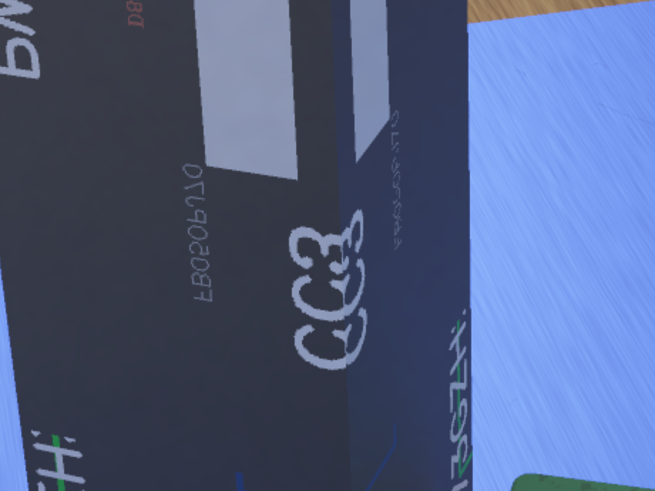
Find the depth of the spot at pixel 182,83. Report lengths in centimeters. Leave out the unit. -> 40
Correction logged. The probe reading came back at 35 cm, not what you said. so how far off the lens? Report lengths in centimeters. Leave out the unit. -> 35
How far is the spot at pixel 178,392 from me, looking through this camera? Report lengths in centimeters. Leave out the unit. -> 38
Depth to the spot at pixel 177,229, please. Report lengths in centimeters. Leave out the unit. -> 36
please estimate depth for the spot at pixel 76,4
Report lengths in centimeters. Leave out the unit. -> 35
